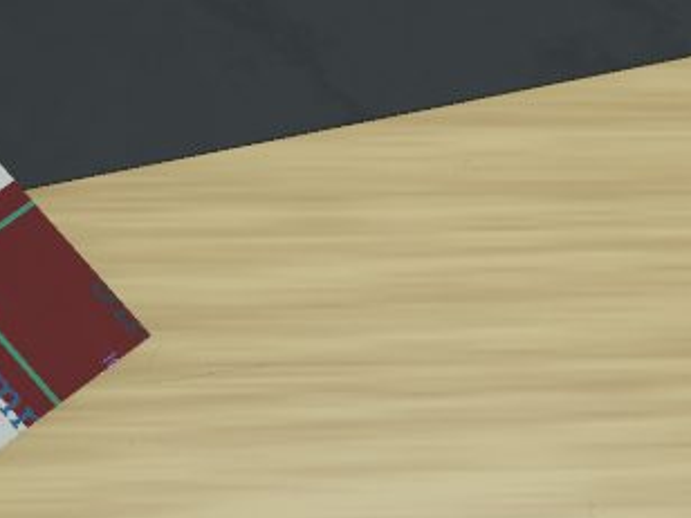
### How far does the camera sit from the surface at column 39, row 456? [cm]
about 104.2 cm

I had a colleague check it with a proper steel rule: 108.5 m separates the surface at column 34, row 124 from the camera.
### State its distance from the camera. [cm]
I think there's been a mix-up: it looks like 108.5 cm, not 108.5 m.

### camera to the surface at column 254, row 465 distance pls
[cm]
about 105.1 cm

